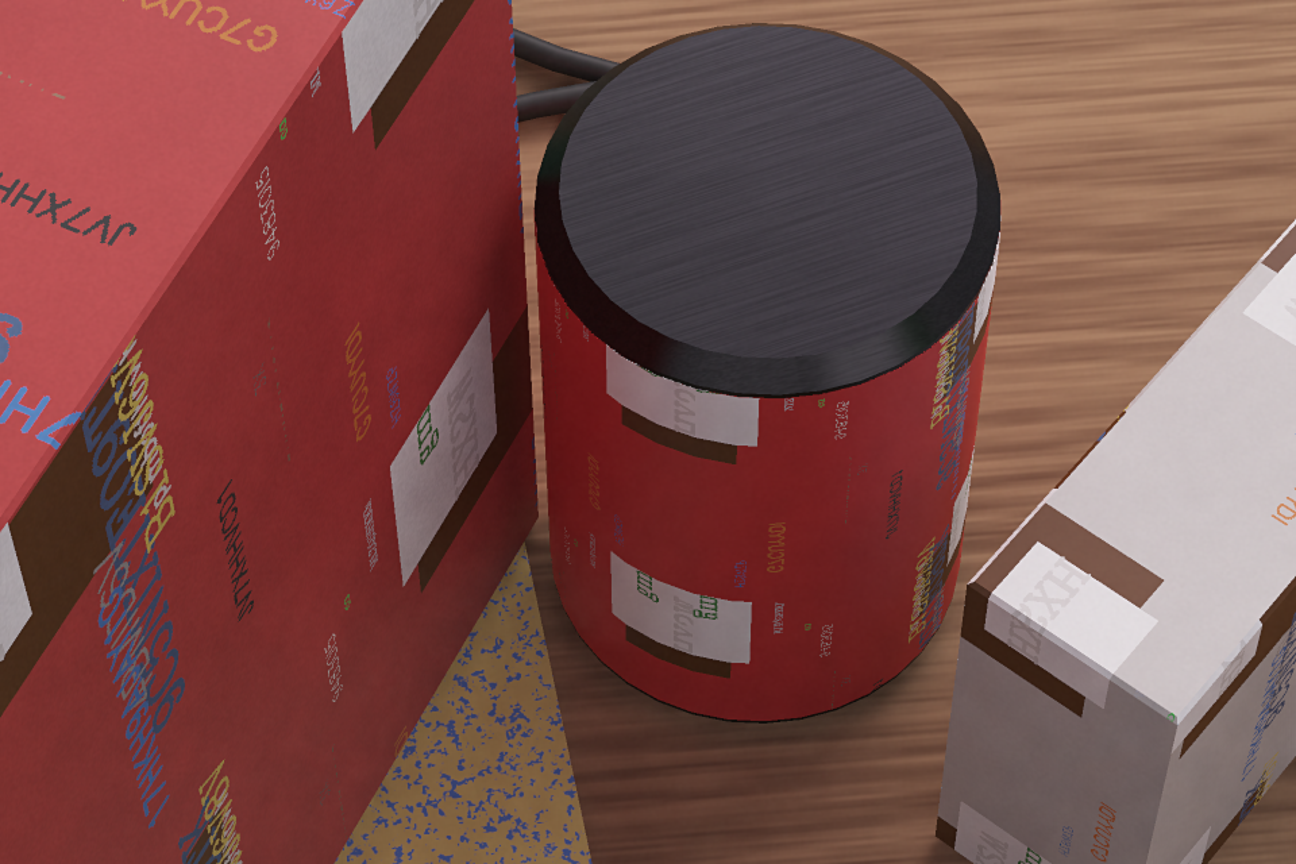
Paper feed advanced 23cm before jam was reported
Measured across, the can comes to 7.2cm.
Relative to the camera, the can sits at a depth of 57.6cm.
